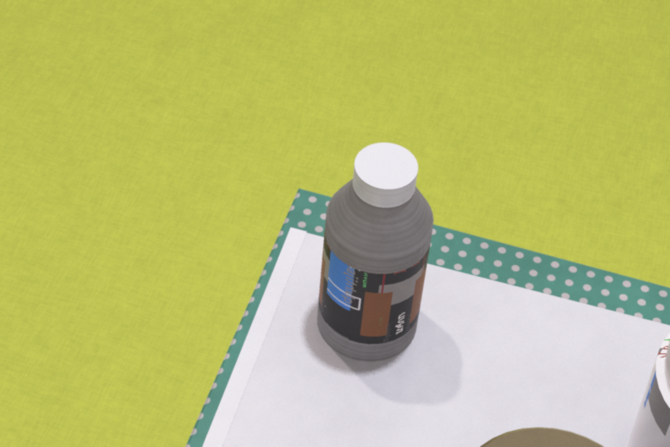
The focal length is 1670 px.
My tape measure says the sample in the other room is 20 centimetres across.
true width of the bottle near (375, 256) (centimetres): 5
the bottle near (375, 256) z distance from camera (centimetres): 80
